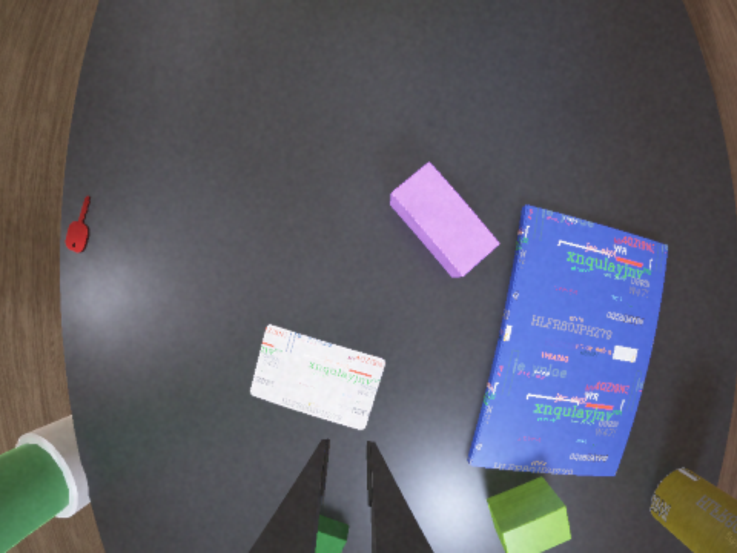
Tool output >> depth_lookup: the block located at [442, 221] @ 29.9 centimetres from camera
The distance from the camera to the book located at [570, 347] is 33 centimetres.
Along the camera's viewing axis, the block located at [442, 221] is 29.9 centimetres out.
